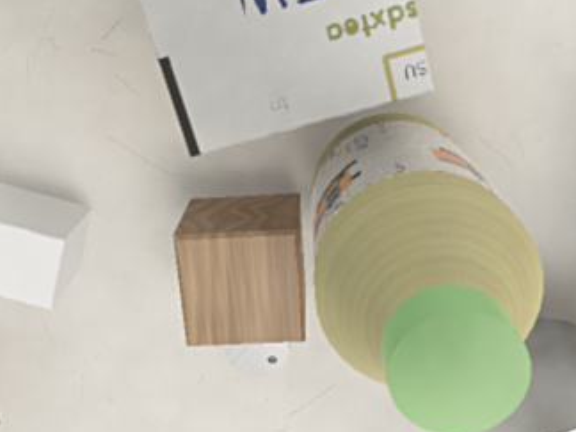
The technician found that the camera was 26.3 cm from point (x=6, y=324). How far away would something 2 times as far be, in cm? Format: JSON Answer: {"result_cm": 52.6}
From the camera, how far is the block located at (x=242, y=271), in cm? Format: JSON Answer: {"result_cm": 21.3}
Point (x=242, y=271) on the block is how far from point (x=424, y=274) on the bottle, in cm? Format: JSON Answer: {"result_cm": 8}
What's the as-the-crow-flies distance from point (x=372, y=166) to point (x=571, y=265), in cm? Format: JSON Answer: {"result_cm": 10.7}
